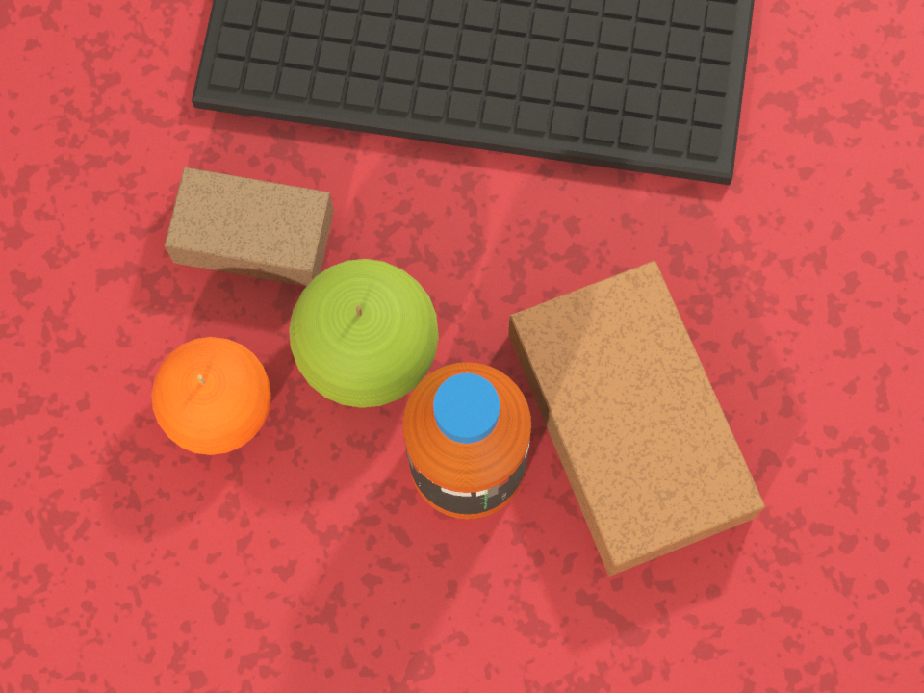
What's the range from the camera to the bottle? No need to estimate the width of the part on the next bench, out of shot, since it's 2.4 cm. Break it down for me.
True span: about 5.9 cm
Endpoints: (404, 440), (528, 440)
Apparent span = 528 - 404 = 124 px
Focal length: about 1650 px
Depth = focal length * true span / apparent span = 1650 * 5.9 / 124 = 78.5 cm
